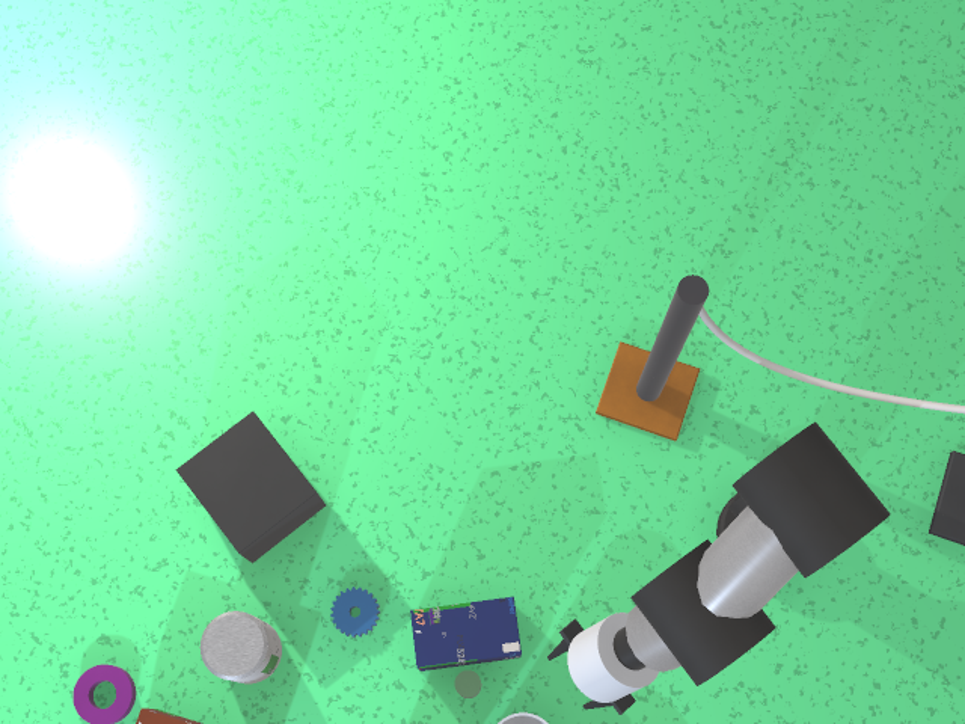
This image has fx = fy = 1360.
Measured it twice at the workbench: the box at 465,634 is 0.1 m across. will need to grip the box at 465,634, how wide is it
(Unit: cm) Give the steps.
Actual size ≈ 10.0 cm (from the question)
So the width is 10.0 cm.
